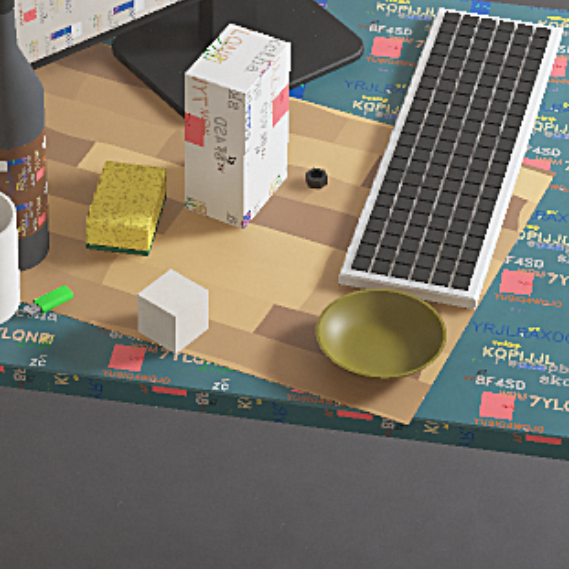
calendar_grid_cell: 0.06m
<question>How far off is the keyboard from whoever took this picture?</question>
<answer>approximately 3.01m</answer>
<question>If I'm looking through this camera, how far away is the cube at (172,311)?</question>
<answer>approximately 2.79m</answer>
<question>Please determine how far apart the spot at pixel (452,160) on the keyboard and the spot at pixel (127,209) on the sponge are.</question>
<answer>approximately 0.33m</answer>
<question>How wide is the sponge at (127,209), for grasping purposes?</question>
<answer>approximately 0.06m</answer>
